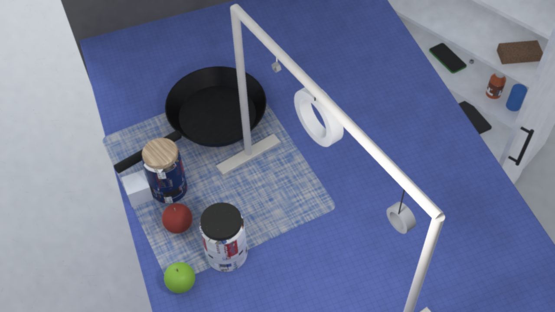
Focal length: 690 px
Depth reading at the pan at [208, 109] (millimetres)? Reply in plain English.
The depth of the pan at [208, 109] is 1665 mm.

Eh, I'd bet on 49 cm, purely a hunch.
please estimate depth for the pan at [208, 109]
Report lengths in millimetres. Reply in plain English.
In camera coordinates, the pan at [208, 109] has a depth of 1665 mm.

